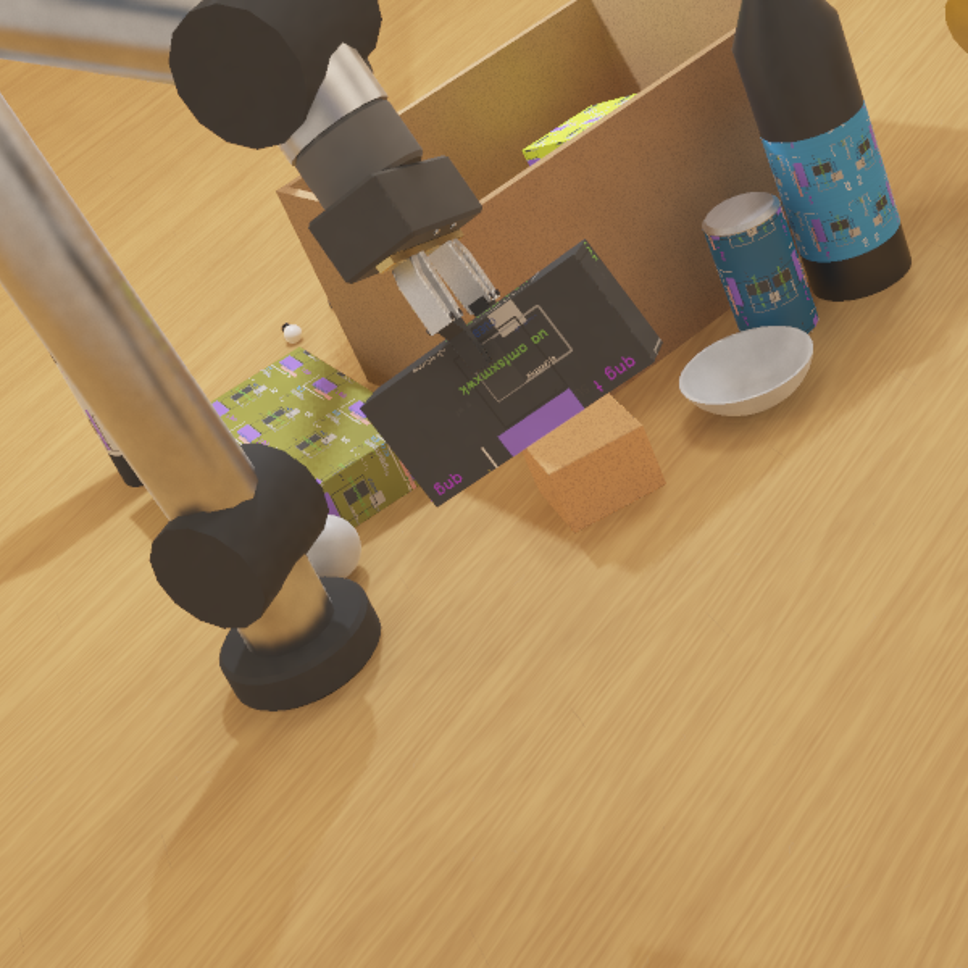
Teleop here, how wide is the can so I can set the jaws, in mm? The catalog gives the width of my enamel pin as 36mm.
64
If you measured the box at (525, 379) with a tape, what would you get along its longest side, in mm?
180
